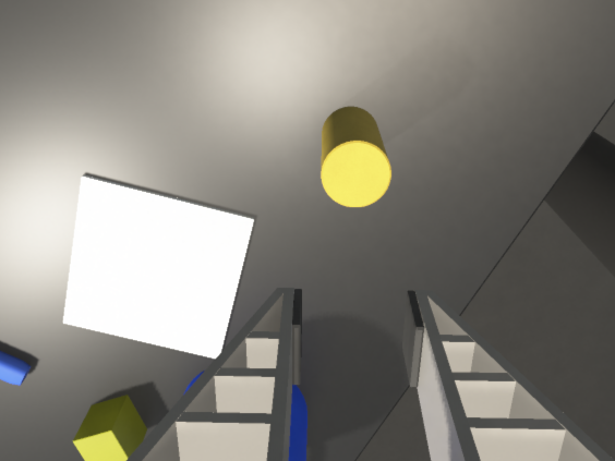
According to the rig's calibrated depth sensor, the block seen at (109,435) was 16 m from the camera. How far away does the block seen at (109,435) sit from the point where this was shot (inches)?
Roughly 15.7 inches. The 16 m figure must have the wrong number or unit.

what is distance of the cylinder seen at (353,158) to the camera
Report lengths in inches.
~11.2 inches

